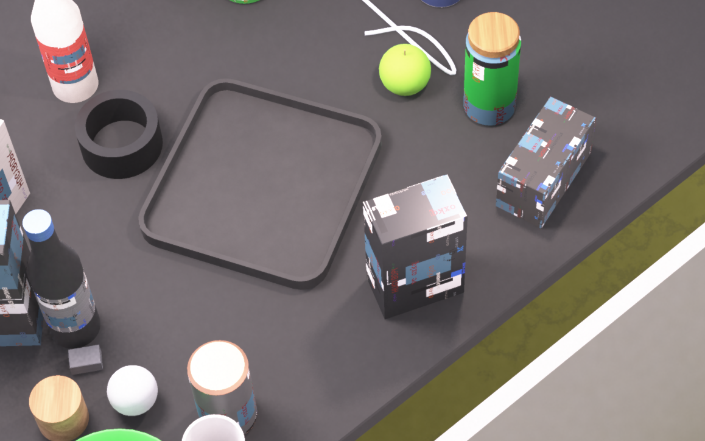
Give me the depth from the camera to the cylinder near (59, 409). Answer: 183 cm
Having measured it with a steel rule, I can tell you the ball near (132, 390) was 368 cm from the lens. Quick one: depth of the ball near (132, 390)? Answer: 368 cm
